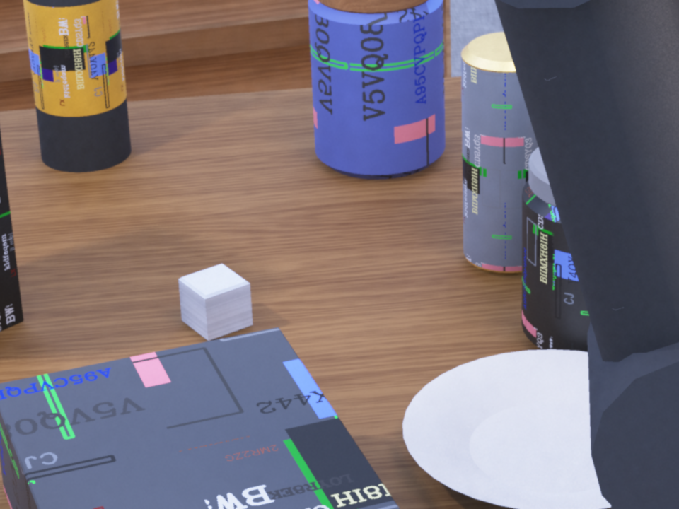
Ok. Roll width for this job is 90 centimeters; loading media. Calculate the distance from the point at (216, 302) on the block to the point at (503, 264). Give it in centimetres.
Roughly 17.4 centimetres in a straight line.
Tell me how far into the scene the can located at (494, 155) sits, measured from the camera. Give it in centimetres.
Close to 118.1 centimetres.
